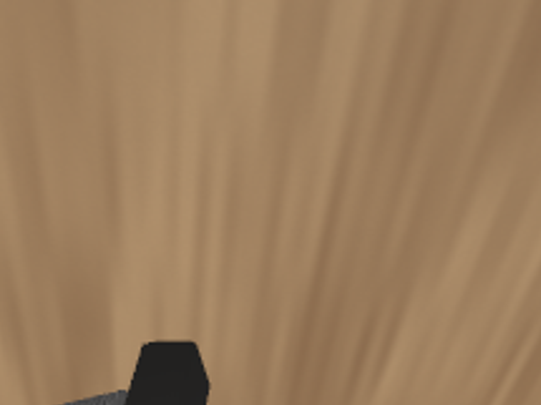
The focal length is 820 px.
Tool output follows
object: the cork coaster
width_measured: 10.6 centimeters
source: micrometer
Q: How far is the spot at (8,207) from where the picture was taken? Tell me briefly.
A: 12.2 centimeters or so.
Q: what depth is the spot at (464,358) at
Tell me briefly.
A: 14.1 centimeters, roughly.
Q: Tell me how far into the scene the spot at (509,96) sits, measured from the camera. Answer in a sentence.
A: I'd say 9.8 centimeters.
